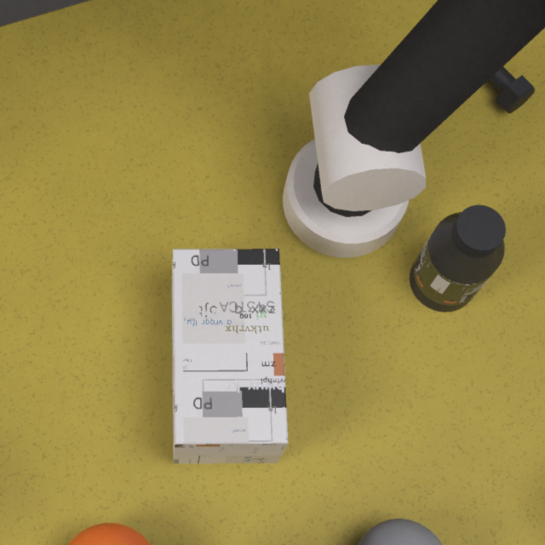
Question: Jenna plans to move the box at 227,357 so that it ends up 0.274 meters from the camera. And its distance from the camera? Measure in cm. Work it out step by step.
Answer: Actual span ≈ 13.5 cm
Endpoints: (228, 248), (230, 462)
Span in the image = √((230 - 228)² + (462 - 248)²) = 214 px
Focal length ≈ 1110 px
Distance = focal length × actual span / span in the image = 1110 × 13.5 / 214 = 70.0 cm
